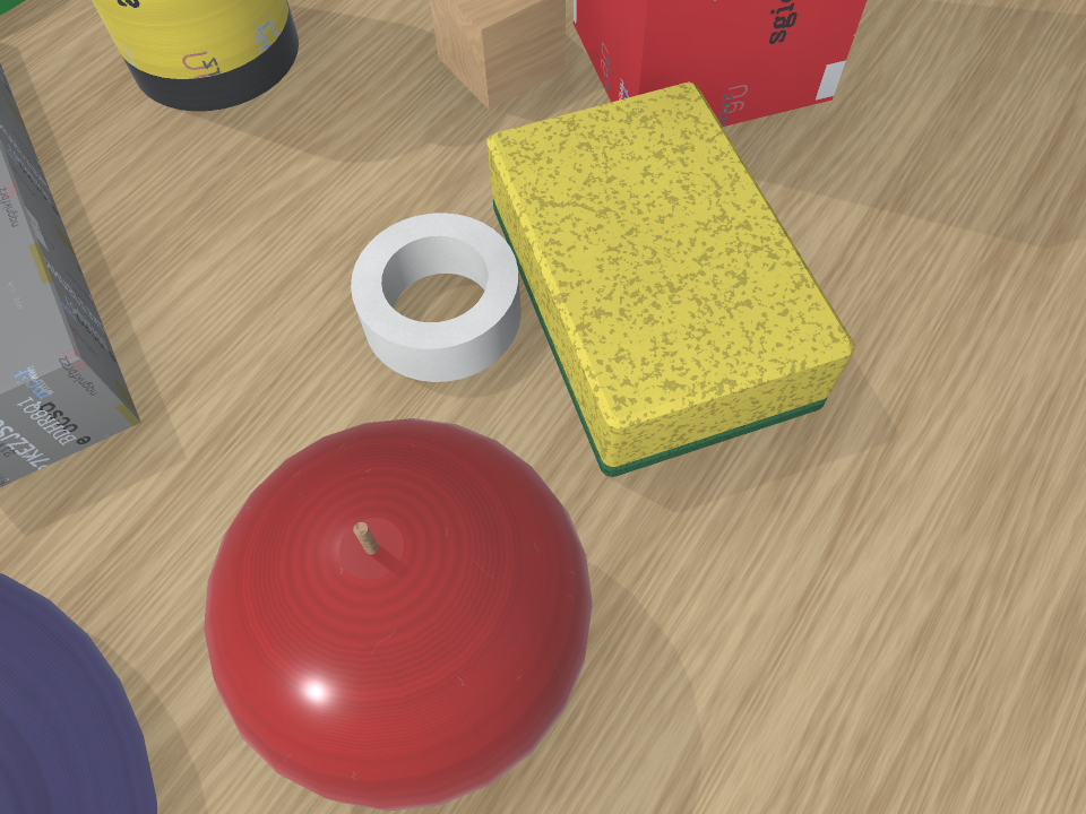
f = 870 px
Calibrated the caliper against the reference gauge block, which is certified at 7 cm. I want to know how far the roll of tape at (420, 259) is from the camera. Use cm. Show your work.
True size ≈ 4.9 cm
Endpoints: (360, 323), (517, 271)
Size in pixels = √((517 − 360)² + (323 − 271)²) = 165 px
Depth = focal length × true size ÷ size in pixels = 870 × 4.9 ÷ 165 = 25.8 cm
